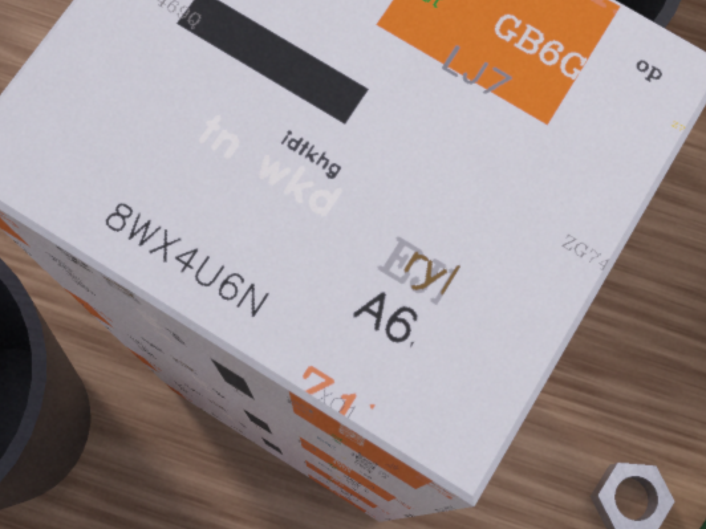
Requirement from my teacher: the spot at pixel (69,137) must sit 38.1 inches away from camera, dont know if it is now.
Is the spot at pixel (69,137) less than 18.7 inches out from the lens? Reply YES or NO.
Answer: YES.
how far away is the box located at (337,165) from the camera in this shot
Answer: 5 inches.
